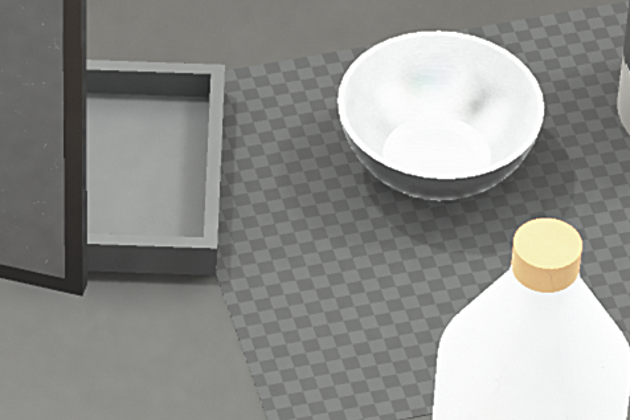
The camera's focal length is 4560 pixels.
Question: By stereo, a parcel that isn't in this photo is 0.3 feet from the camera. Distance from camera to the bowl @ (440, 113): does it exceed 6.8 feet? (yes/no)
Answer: Yes

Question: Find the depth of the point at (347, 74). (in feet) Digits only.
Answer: 8

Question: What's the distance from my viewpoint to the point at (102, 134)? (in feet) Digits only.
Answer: 8.1

